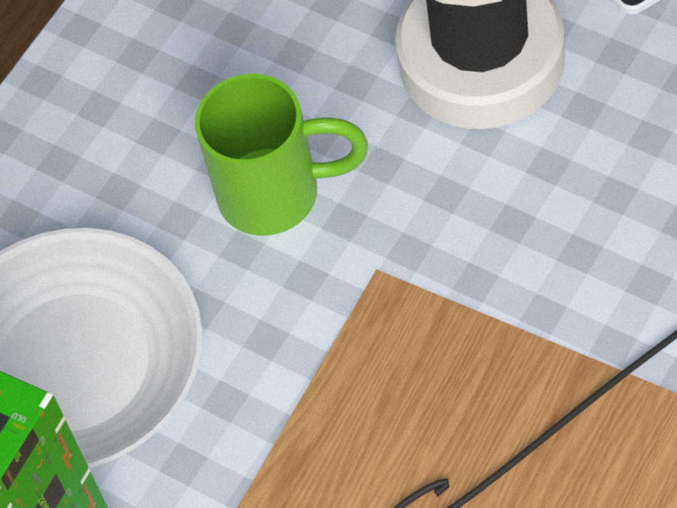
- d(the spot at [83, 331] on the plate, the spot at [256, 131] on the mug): 17 centimeters.
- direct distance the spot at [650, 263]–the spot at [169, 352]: 30 centimeters.
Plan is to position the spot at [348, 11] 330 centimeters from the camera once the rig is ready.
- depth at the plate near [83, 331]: 141 centimeters.
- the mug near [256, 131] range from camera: 144 centimeters.
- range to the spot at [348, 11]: 151 centimeters.
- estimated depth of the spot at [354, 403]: 137 centimeters.
